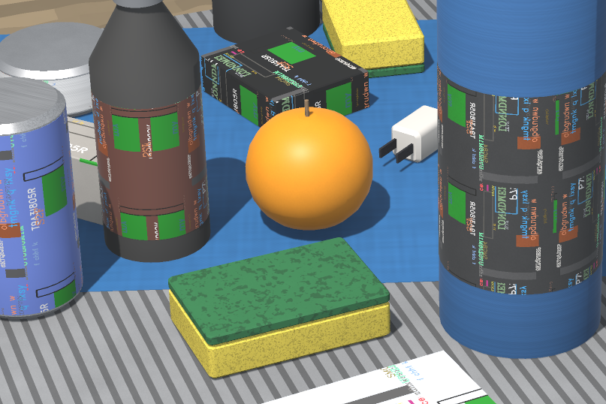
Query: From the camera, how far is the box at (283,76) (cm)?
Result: 141.1 centimetres
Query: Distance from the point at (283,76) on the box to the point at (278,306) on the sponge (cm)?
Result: 28.1 centimetres
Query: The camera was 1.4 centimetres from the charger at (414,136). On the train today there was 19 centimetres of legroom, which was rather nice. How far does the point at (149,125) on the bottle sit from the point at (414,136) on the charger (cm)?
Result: 20.1 centimetres
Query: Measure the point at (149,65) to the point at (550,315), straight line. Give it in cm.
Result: 26.1 centimetres
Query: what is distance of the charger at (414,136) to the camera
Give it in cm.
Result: I think there's been a mix-up: it looks like 134.9 centimetres, not 1.4 centimetres.
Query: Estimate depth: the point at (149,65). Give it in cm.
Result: 120.8 centimetres
